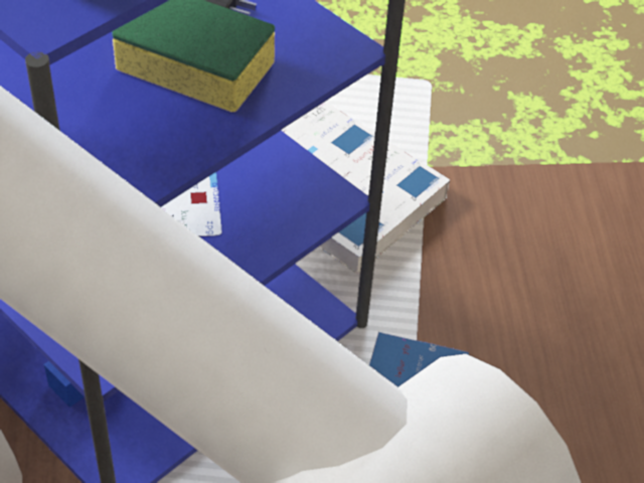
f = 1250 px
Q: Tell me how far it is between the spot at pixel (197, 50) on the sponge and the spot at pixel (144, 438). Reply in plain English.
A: Approximately 410 millimetres.
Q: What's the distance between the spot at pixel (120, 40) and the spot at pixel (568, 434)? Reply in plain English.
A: It's about 581 millimetres.
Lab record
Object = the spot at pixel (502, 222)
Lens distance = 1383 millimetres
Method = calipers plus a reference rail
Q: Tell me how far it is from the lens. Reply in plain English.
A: That's 1383 millimetres.
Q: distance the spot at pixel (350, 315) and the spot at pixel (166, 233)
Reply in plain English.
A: 742 millimetres
